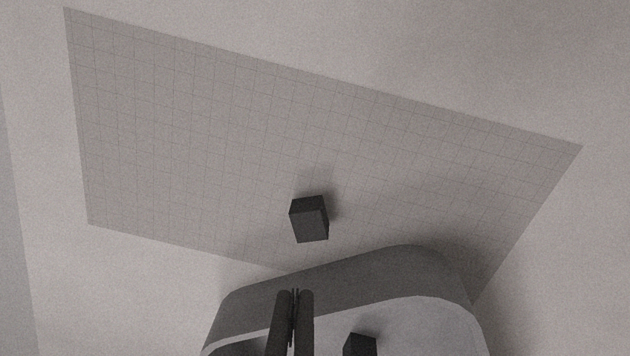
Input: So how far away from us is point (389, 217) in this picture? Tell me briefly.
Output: 0.308 m or so.
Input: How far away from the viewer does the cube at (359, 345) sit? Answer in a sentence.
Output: It's 0.369 m away.
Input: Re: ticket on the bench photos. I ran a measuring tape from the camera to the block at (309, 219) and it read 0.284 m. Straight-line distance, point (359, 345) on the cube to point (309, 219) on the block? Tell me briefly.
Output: Straight line: 0.185 m.
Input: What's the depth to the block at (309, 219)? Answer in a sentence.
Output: It's 0.284 m, as stated.
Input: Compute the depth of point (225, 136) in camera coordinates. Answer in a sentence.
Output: The depth is 0.282 m.
